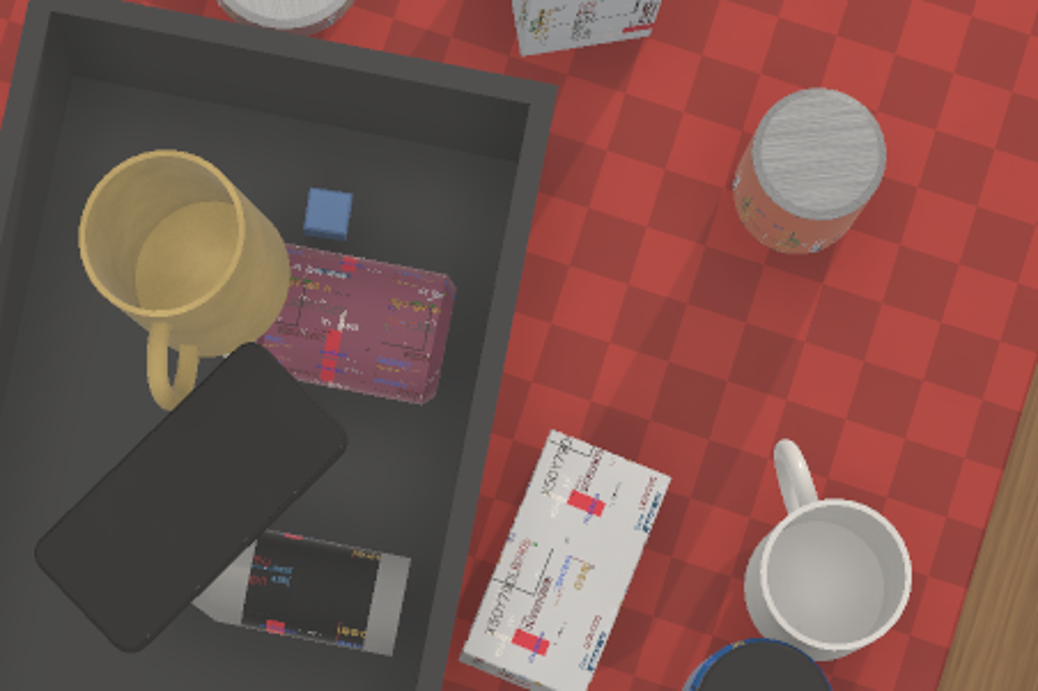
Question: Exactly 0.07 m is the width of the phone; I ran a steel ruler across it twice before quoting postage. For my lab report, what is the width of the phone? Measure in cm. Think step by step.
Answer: Actual span: about 7.0 cm (as stated)
Answer: 7.0 cm
